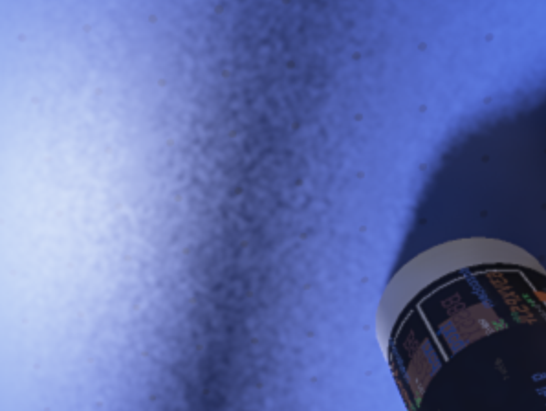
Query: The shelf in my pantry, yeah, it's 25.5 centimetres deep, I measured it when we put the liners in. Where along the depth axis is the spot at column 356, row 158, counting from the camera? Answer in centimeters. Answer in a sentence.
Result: The camera sees the spot at column 356, row 158 at a depth of 23.7 cm.
